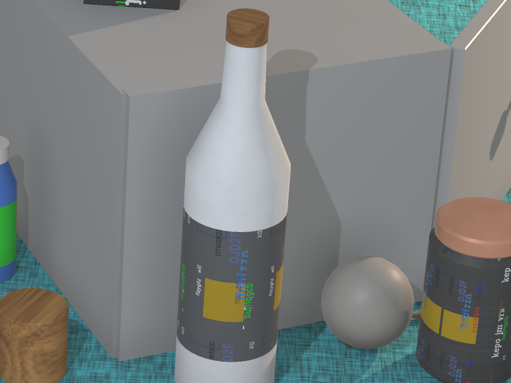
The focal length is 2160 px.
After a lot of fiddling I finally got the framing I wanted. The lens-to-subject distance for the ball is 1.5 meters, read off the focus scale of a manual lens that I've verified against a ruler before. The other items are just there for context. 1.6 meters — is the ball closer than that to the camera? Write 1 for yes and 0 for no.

1

